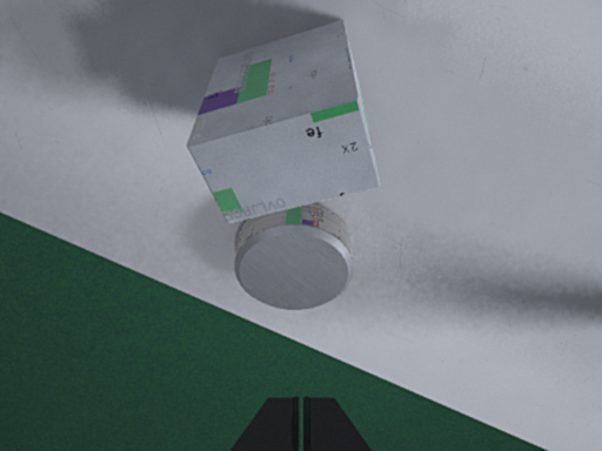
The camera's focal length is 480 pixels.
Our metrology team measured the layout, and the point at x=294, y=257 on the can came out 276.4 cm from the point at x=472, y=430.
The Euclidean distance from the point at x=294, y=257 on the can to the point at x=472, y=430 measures 276.4 cm.
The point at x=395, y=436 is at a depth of 276.2 cm.
